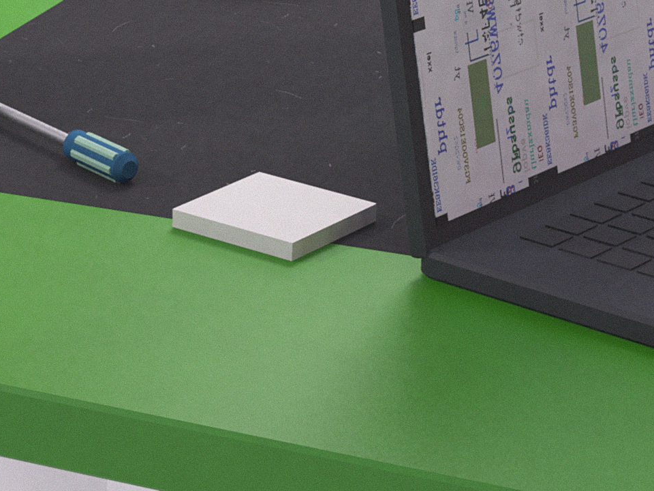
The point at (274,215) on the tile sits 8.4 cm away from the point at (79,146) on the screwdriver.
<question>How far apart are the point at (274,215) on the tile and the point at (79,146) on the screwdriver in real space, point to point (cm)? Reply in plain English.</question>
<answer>Based on your figure, 8.4 cm.</answer>
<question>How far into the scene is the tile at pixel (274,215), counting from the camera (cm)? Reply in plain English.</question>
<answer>Depth: 83.5 cm.</answer>
